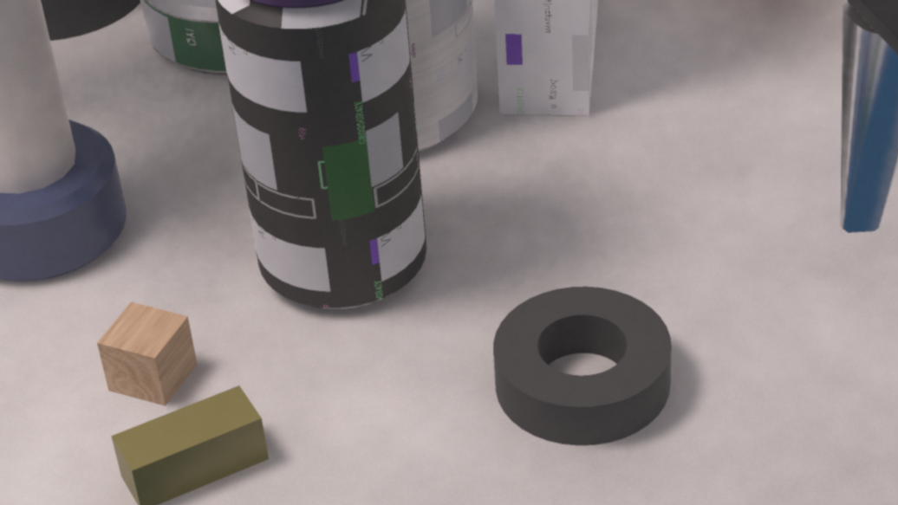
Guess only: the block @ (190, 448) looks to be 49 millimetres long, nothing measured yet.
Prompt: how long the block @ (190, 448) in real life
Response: 50 millimetres

